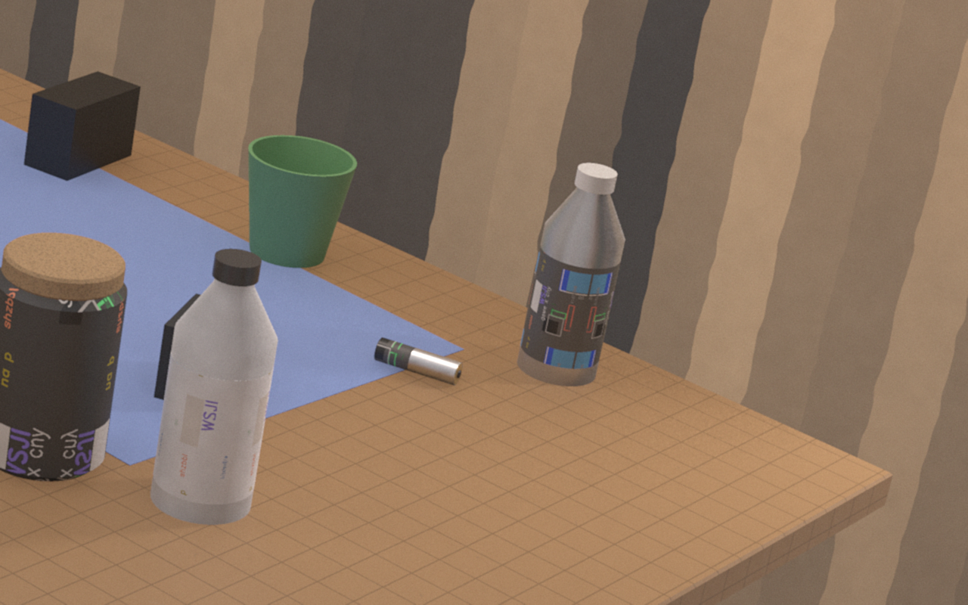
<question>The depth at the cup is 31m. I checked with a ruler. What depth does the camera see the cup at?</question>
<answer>It looks closer to 2.12m, so I'd double-check that 31m.</answer>
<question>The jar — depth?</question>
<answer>Roughly 1.71m.</answer>
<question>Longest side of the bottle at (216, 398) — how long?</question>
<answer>That's around 0.18m.</answer>
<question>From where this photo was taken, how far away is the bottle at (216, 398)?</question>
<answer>1.7m or so.</answer>
